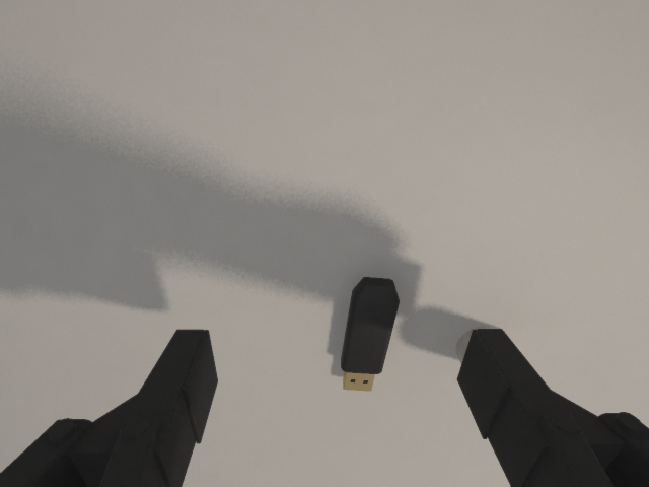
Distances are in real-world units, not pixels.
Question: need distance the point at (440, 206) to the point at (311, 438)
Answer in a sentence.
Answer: The 3D distance between the point at (440, 206) and the point at (311, 438) comes to 5.1 inches.

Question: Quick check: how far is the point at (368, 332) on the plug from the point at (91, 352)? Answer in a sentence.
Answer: From the point at (368, 332) on the plug to the point at (91, 352) it is 4.4 inches.

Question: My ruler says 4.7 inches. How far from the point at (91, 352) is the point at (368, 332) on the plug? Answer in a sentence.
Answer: A straight line from the point at (368, 332) on the plug to the point at (91, 352) would be 4.7 inches long.

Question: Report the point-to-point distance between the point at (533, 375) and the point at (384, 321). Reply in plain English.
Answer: Straight-line distance, the point at (533, 375) to the point at (384, 321): 2 inches.

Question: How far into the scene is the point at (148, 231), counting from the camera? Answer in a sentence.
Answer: The camera is separated from the point at (148, 231) by 4.8 inches.

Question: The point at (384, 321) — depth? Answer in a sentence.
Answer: The distance from the camera to the point at (384, 321) is 5.2 inches.

